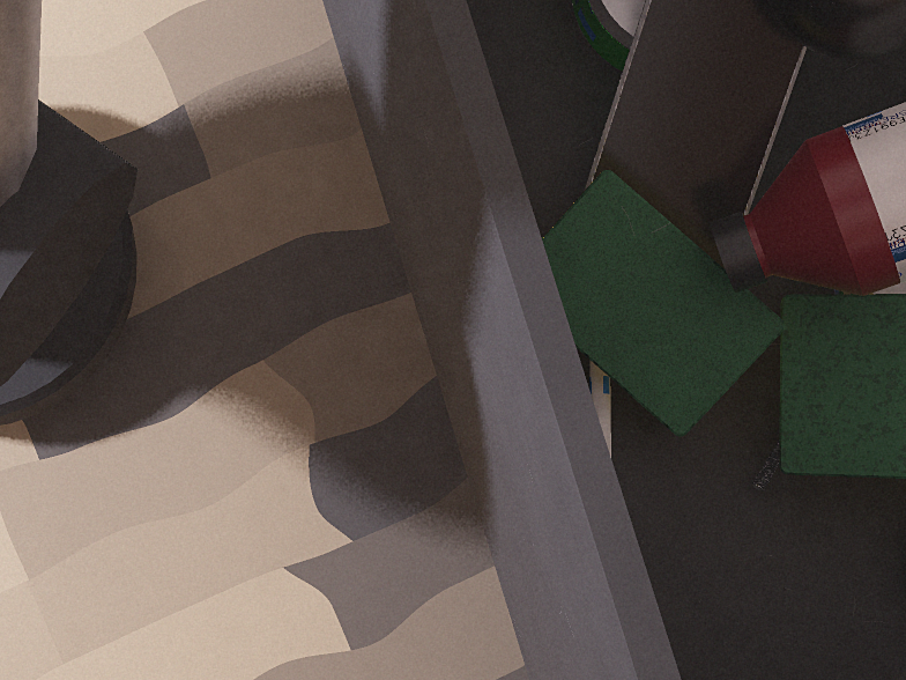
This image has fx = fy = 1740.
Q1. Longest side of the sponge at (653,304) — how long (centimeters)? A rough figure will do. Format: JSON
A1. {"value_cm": 10}

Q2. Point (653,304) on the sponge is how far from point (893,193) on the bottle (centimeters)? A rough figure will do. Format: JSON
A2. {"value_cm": 11}

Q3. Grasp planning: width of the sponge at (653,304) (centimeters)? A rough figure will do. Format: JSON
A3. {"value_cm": 6}

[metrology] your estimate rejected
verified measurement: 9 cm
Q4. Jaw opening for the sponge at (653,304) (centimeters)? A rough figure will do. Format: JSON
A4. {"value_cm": 9}

